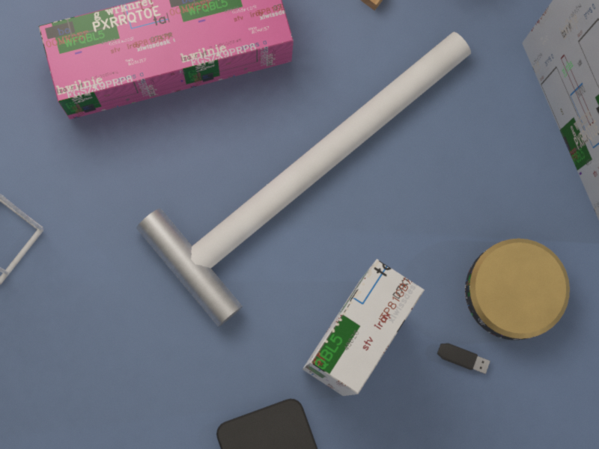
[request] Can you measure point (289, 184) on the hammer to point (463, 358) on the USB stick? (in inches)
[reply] 8.3
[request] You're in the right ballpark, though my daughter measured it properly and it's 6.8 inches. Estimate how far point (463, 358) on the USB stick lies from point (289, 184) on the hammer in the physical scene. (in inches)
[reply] 6.8
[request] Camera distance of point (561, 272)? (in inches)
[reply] 35.5
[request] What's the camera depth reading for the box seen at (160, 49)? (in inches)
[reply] 35
